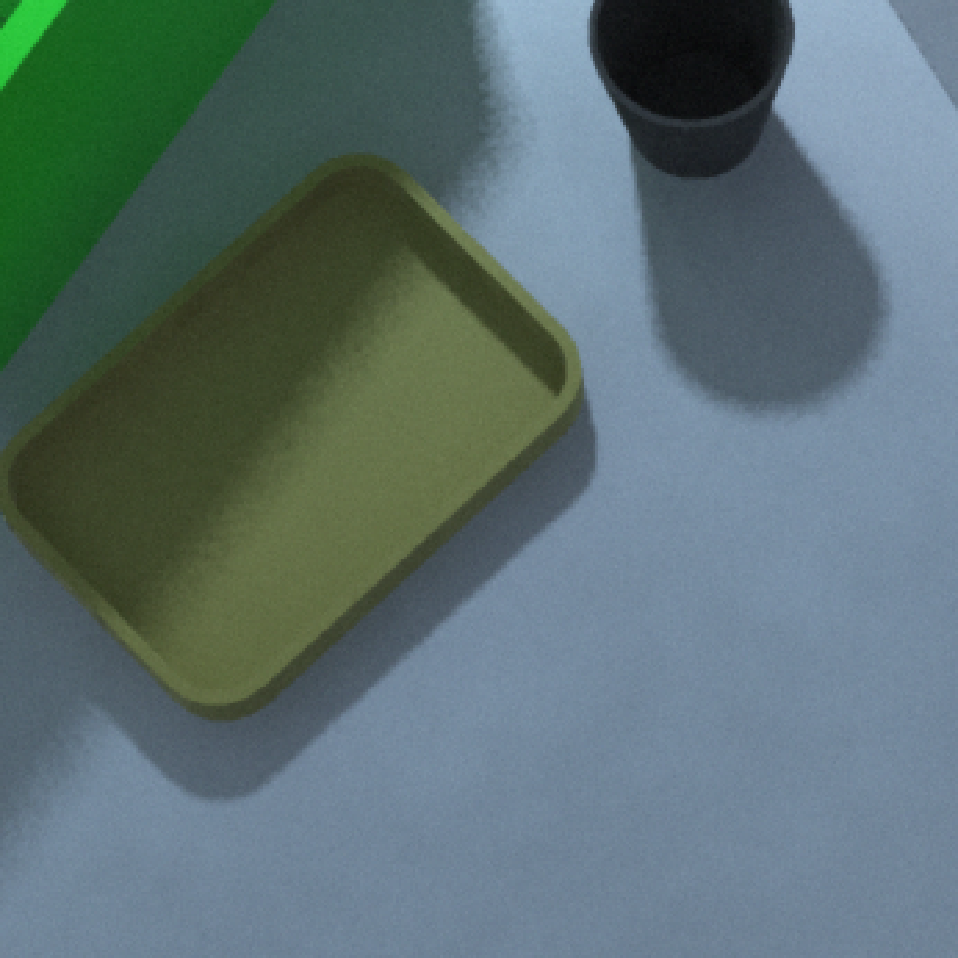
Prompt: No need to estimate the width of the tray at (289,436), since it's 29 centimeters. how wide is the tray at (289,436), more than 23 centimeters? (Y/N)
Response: Y

